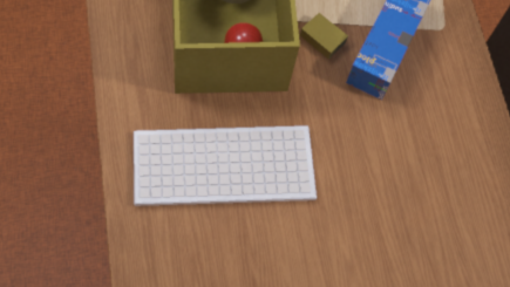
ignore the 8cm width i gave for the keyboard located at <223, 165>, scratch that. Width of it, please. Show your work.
Distance from the camera ~ 152.6 cm
Edges: (223, 129), (225, 202)
Apparent size = sqrt((225 - 223)**2 + (202 - 129)**2) = 73 px
Focal length ~ 910 px
Actual size = distance from the camera * apparent size / focal length = 152.6 * 73 / 910 = 12.2 cm
